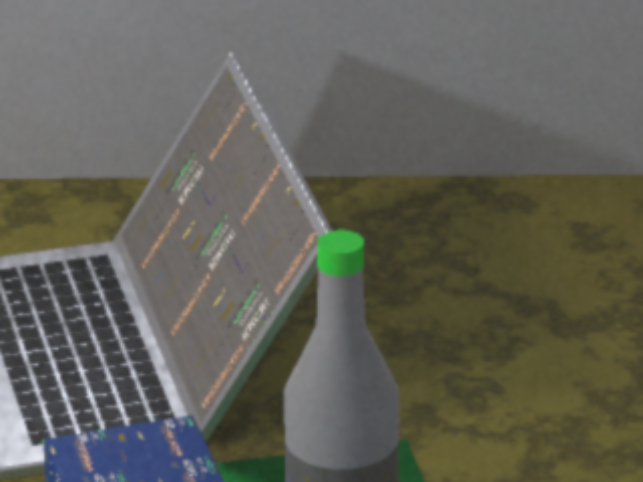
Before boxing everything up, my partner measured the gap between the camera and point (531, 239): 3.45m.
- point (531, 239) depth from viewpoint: 3.45m.
